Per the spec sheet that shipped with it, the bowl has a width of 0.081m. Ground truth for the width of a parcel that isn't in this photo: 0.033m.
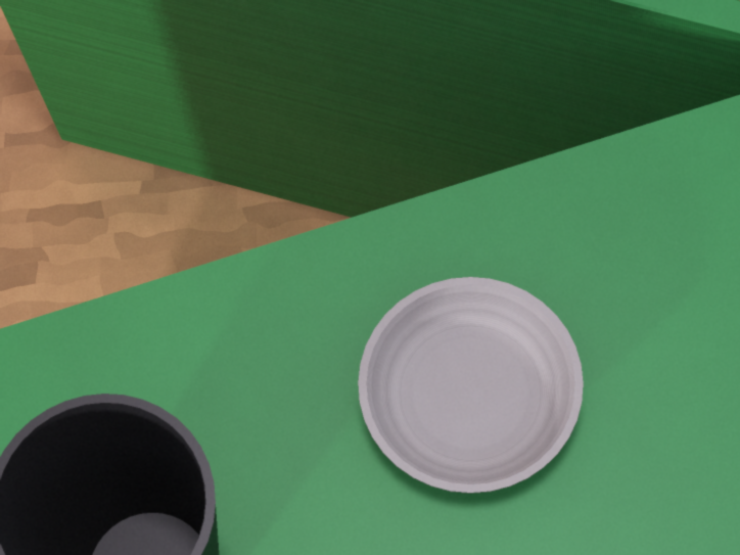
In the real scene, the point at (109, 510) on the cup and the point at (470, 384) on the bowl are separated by 0.14m, point to point.
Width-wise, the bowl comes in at 0.081m.
